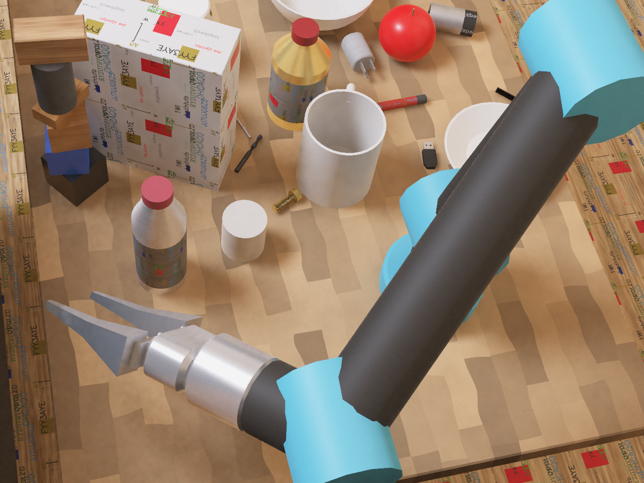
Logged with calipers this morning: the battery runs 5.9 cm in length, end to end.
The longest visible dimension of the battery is 5.9 cm.
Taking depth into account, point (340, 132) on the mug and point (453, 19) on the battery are 24.6 cm apart.
